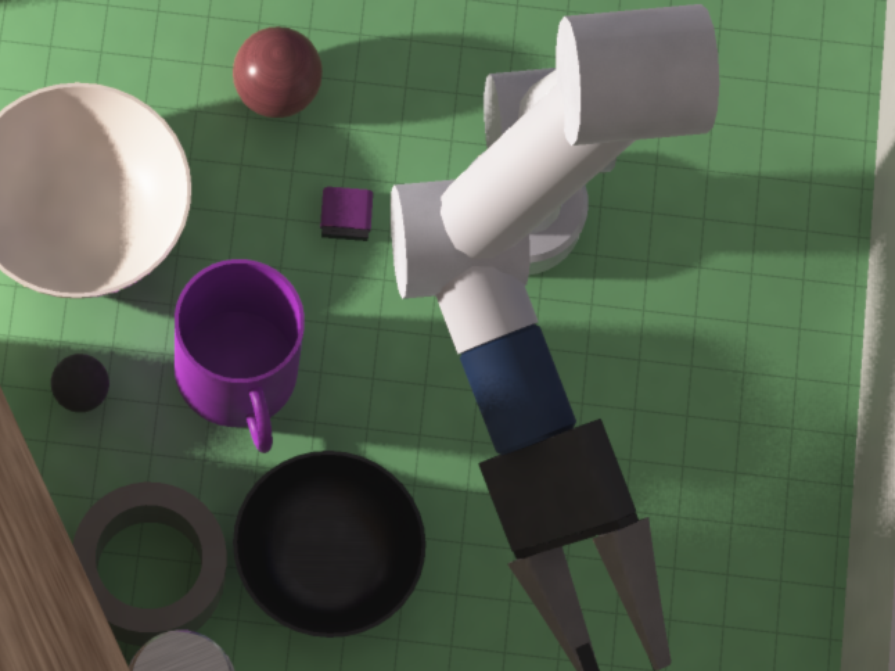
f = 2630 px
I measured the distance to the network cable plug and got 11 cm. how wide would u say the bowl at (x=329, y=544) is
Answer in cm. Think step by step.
Depth ≈ 188.3 cm
Edge pixels: (233, 544), (424, 544)
Size in pixels = 424 - 233 = 191 px
Actual size = depth · size in pixels / focal length = 188.3 · 191 / 2630 = 13.7 cm
